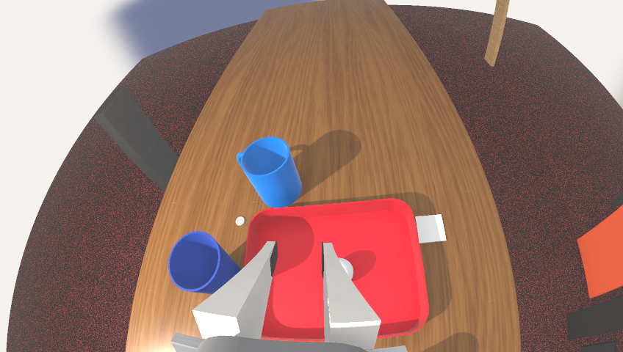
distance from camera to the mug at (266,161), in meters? 0.457 m or so.
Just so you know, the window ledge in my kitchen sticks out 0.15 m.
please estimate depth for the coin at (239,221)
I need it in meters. Roughly 0.442 m from the viewpoint.
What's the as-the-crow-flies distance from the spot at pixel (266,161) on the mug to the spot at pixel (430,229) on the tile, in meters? About 0.317 m.
